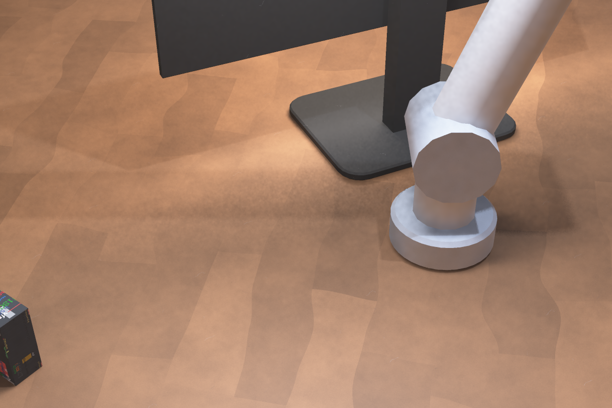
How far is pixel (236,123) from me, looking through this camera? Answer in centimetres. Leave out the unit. 111.5
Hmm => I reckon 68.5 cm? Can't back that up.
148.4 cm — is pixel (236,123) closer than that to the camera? yes
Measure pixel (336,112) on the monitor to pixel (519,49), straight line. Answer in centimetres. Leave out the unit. 34.9
